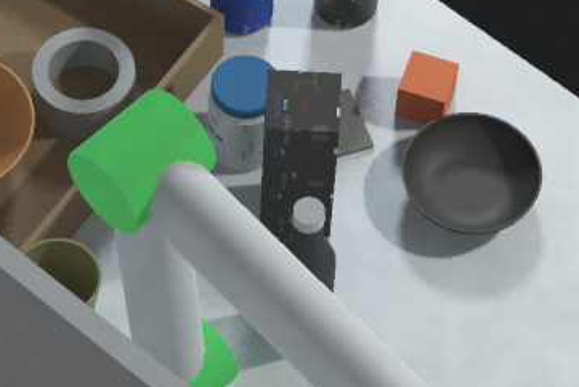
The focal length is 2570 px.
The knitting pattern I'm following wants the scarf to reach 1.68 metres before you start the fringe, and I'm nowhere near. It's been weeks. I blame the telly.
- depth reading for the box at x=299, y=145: 2.51 metres.
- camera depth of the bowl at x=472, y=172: 2.71 metres.
